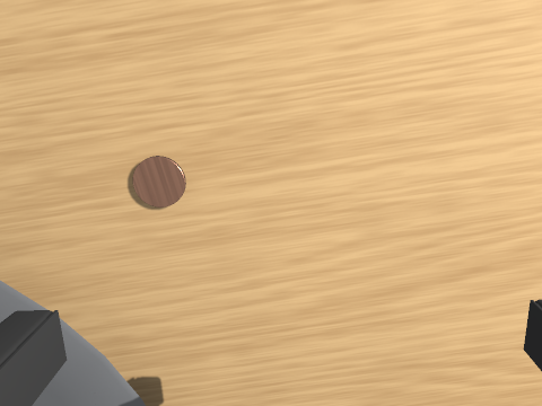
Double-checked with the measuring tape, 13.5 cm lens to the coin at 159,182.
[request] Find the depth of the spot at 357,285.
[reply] 14.2 cm
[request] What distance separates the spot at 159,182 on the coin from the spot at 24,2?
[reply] 5.8 cm
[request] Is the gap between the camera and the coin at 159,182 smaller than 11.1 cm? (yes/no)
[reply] No
